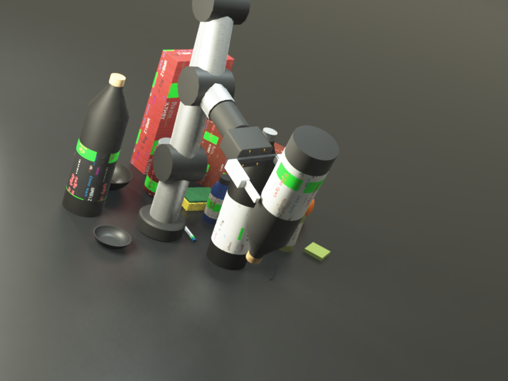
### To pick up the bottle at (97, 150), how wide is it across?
approximately 9 centimeters

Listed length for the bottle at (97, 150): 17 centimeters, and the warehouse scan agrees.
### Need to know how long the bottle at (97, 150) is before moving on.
17 centimeters

